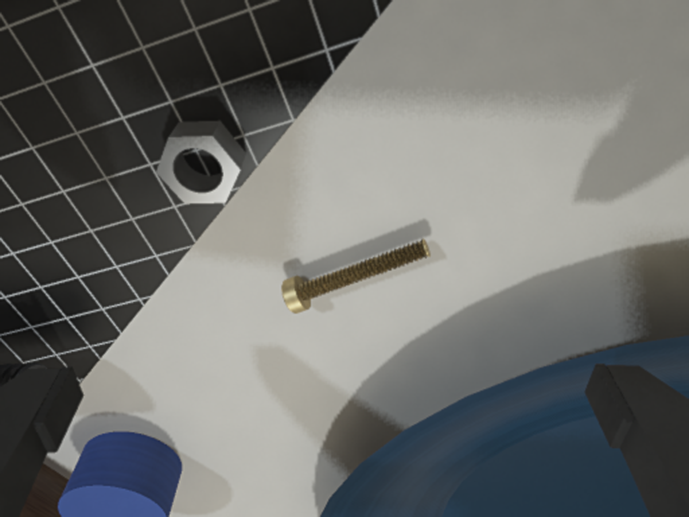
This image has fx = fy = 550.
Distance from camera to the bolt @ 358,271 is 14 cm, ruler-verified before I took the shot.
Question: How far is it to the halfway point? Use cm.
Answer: 7

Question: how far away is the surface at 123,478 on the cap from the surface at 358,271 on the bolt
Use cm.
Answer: 11

